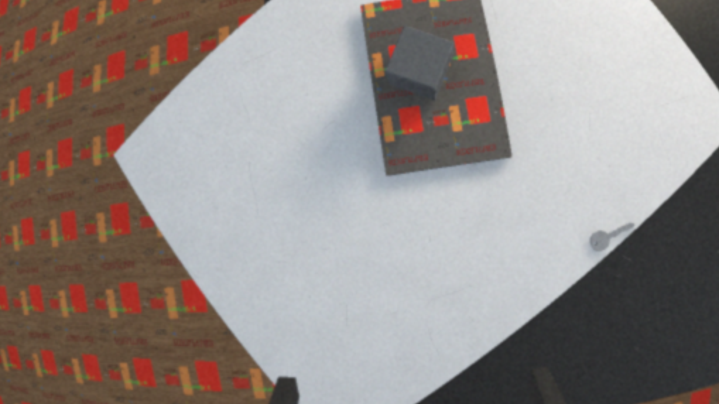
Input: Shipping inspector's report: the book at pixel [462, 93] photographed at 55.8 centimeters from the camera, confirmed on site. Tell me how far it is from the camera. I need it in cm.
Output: 55.8 centimeters
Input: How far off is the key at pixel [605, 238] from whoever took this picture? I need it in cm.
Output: 53.5 centimeters
